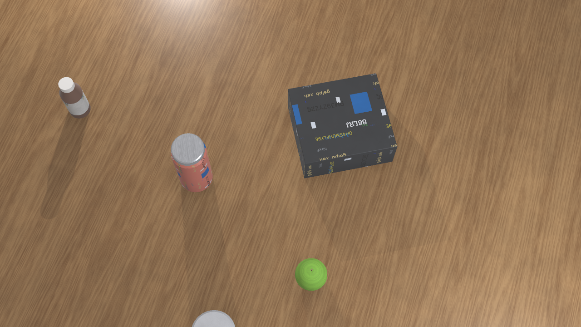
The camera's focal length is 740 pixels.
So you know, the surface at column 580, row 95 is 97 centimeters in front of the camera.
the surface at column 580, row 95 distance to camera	97 centimeters
